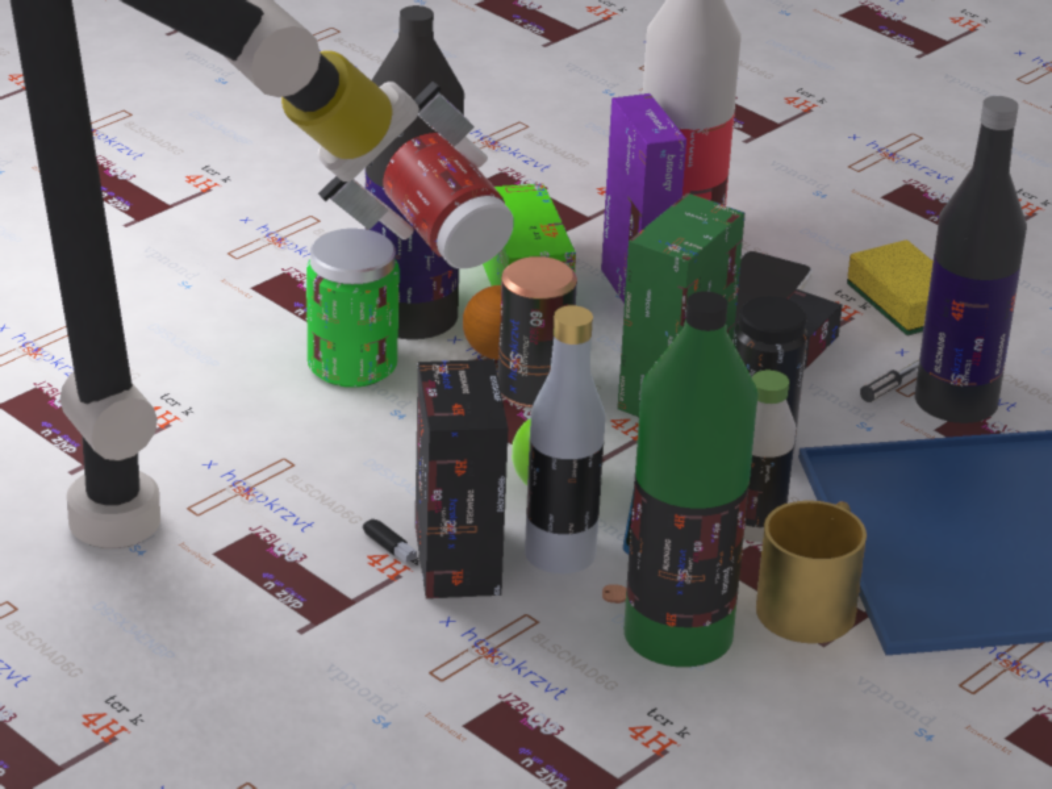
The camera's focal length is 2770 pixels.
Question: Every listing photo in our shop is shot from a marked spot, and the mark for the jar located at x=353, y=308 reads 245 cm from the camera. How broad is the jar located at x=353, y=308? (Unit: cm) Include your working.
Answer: Distance from the camera ≈ 245.0 cm (from the question)
Edges: (307, 308), (397, 308)
Size in pixels = 397 − 307 = 90 px
Actual size = distance from the camera × size in pixels ÷ focal length = 245.0 × 90 ÷ 2770 = 8.0 cm
